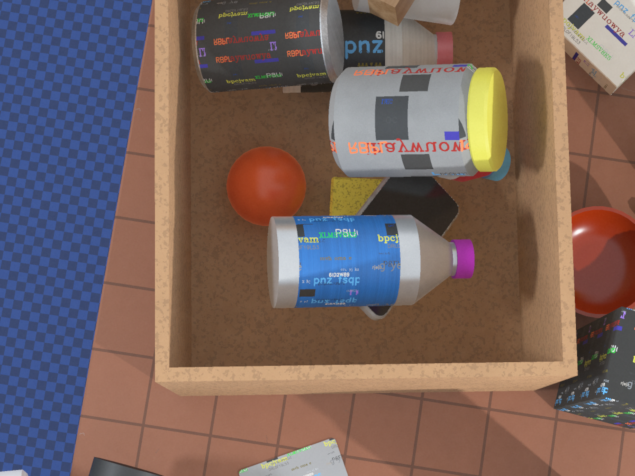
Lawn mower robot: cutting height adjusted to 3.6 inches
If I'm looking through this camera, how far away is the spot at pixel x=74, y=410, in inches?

87.5 inches

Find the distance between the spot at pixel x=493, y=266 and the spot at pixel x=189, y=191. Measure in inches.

10.5 inches

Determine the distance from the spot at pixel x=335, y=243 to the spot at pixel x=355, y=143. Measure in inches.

3.1 inches

